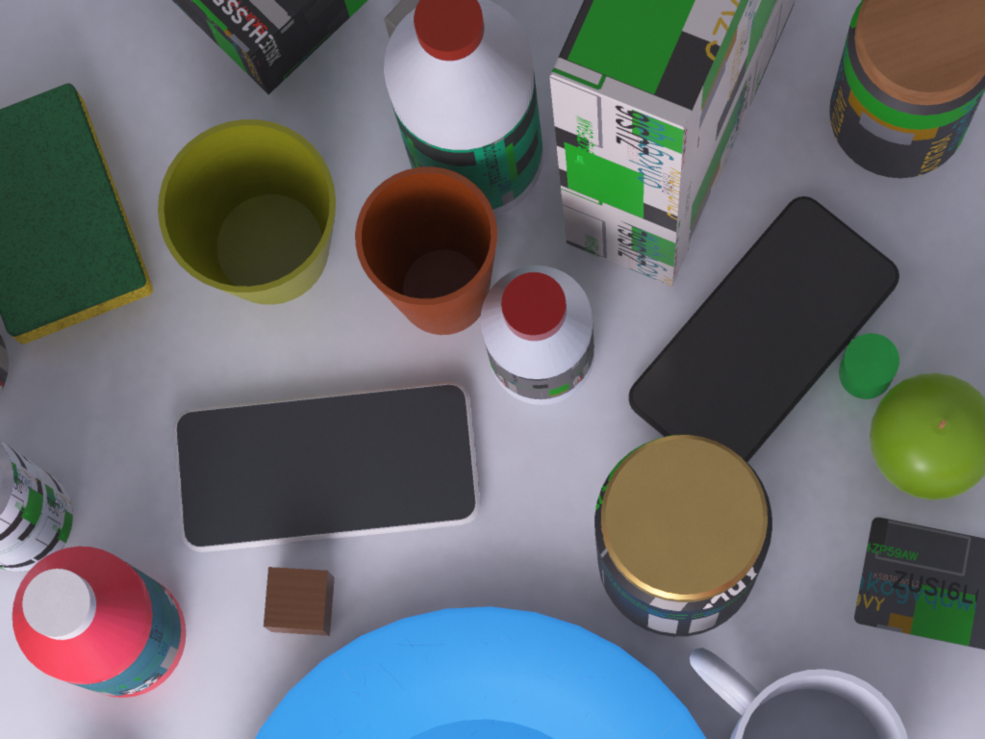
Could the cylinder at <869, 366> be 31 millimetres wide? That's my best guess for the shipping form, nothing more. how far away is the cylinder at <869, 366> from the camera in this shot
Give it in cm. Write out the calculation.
Actual span ≈ 2.7 cm
Edges: (843, 355), (894, 376)
Apparent span = √((894 − 843)² + (376 − 355)²) = 55 px
Focal length ≈ 2520 px
Depth = focal length × actual span / apparent span = 2520 × 2.7 / 55 = 123.7 cm
